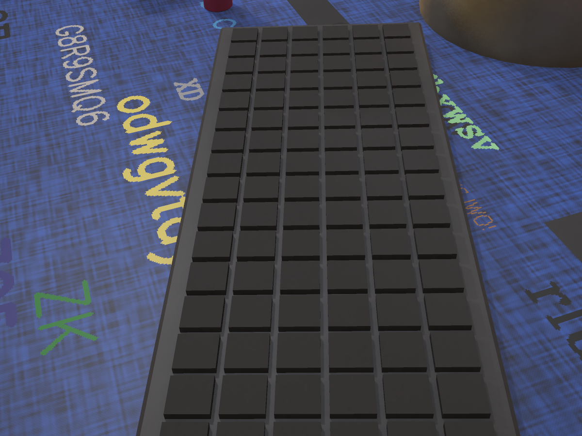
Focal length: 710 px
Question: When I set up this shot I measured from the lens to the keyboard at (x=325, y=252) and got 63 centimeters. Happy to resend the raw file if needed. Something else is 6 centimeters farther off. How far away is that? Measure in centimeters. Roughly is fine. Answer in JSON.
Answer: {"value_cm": 69}

